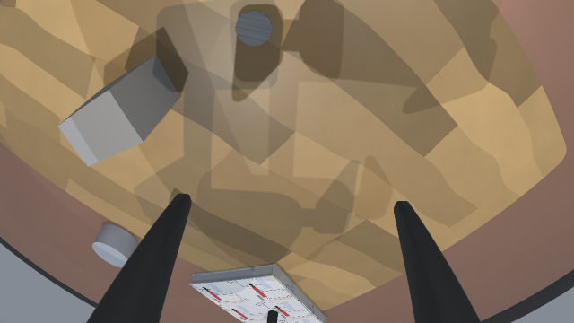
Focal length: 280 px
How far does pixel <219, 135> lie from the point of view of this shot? 19.1 cm
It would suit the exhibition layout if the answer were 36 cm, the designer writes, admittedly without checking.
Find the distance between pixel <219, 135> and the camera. 19.1 cm
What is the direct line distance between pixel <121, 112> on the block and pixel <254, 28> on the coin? 8.3 cm
